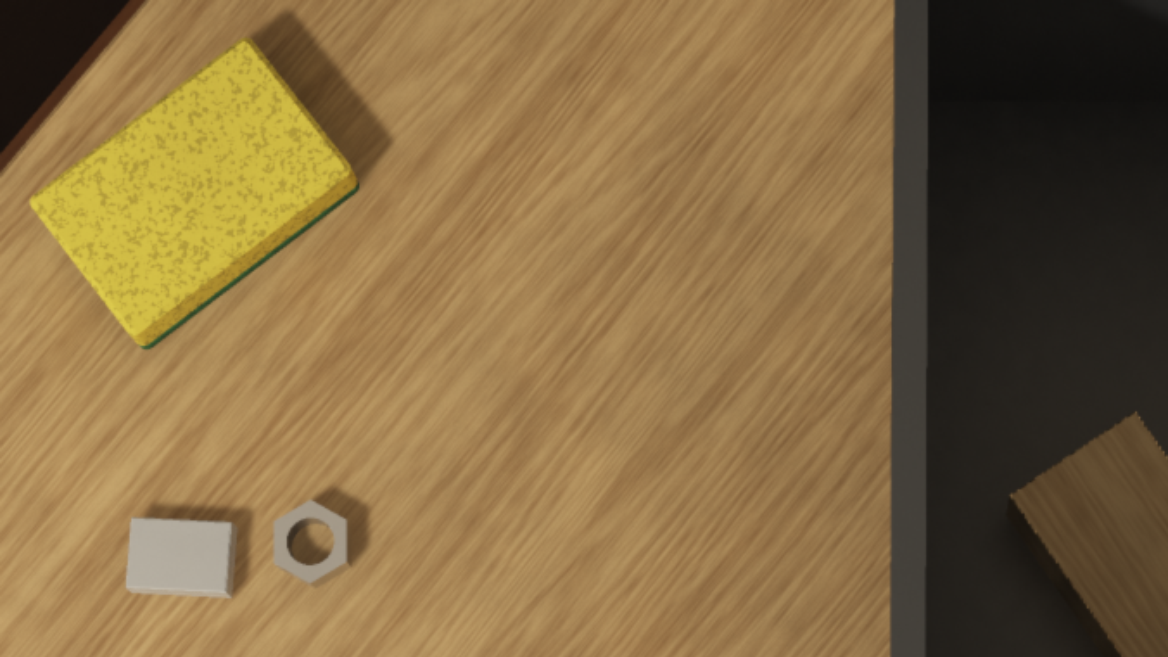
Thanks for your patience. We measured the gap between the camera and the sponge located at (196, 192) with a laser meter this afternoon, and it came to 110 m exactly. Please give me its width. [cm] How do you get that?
110 m can't be right, so I'll go by the picture.
Depth ≈ 143.5 cm
Edges: (138, 117), (253, 268)
Size in pixels = √((253 - 138)² + (268 - 117)²) = 190 px
Focal length ≈ 4060 px
True size = depth × size in pixels / focal length = 143.5 × 190 / 4060 = 6.7 cm
